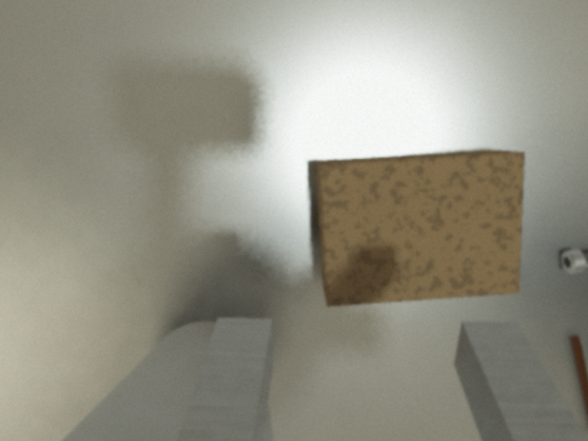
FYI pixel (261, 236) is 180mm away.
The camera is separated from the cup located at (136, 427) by 105mm.
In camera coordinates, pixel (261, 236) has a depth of 180mm.
